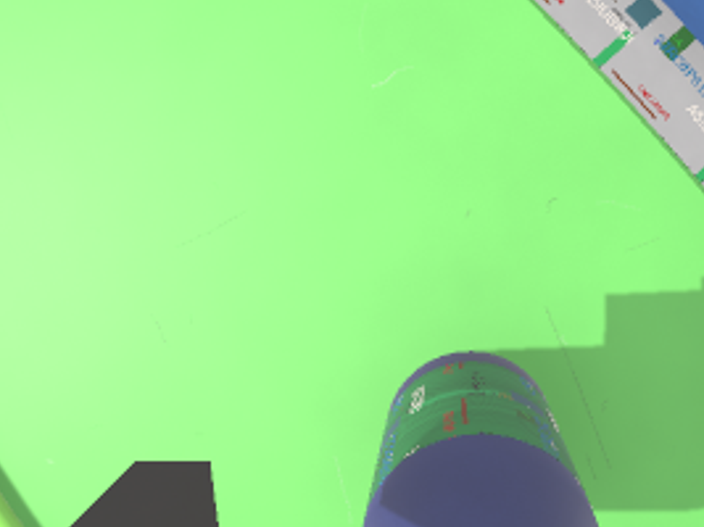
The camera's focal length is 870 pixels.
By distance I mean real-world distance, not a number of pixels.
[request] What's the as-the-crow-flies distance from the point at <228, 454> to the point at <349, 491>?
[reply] Roughly 4.2cm
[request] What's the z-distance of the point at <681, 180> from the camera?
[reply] Roughly 25.3cm
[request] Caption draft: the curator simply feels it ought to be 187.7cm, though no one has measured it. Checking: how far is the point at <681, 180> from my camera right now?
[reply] Roughly 25.3cm
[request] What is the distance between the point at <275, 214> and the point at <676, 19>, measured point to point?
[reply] Roughly 95.1cm
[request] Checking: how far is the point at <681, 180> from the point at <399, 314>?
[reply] Roughly 9.7cm
